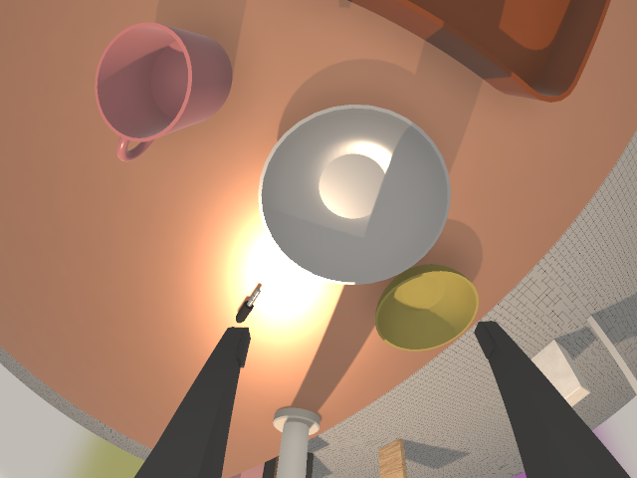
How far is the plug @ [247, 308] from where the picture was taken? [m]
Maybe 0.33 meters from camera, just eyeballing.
I'd estimate 0.365 m.
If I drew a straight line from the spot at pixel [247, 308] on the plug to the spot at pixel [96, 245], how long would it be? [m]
Around 0.239 m, point to point.
